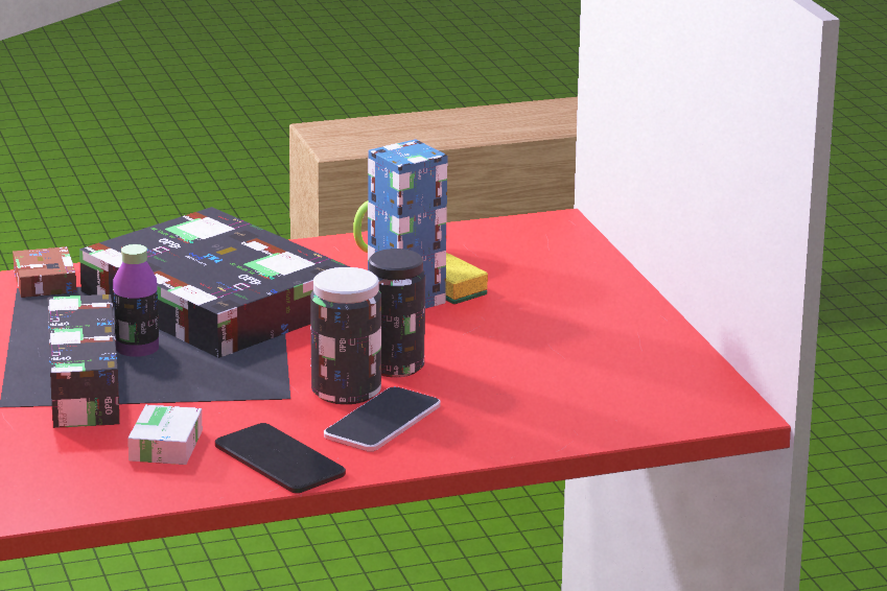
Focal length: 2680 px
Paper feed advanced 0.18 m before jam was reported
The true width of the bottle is 0.05 m.
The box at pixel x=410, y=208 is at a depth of 3.28 m.
